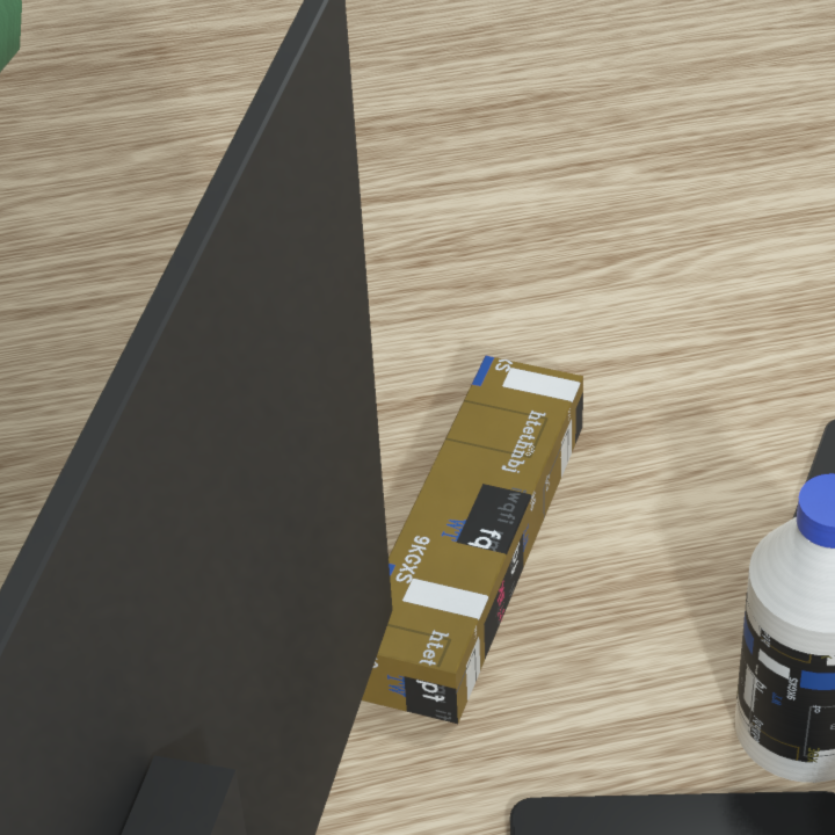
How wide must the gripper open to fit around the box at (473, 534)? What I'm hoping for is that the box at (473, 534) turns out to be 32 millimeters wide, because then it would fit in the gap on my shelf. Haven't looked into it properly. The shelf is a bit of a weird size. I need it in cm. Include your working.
Depth ≈ 105.3 cm
Endpoints: (411, 512), (525, 560)
Size in the image = √((525 − 411)² + (560 − 512)²) = 124 px
Focal length ≈ 2210 px
Real size = depth × size in the image ÷ focal length = 105.3 × 124 ÷ 2210 = 5.9 cm
